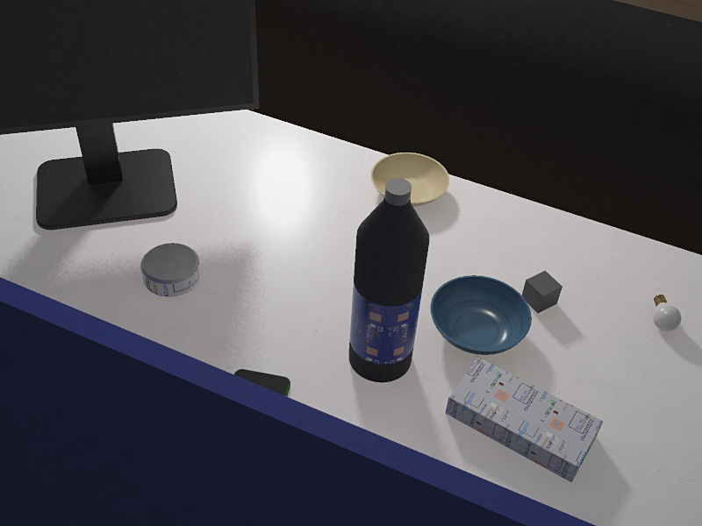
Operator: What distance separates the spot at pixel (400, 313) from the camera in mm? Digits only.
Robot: 1067
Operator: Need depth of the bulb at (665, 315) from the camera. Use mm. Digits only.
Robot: 1227
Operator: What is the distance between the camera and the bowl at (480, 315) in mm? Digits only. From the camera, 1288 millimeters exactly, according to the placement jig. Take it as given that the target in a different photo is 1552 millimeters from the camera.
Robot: 1288
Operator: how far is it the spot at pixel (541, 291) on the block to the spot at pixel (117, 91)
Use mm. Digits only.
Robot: 717
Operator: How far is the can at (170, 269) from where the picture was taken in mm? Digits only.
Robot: 1283
